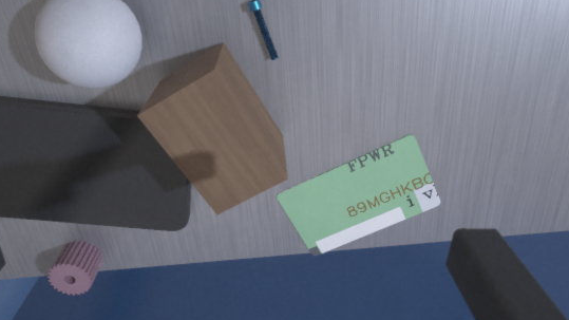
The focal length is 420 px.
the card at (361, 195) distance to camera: 25 centimeters
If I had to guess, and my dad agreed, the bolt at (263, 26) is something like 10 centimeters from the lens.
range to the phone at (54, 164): 22 centimeters
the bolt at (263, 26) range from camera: 20 centimeters
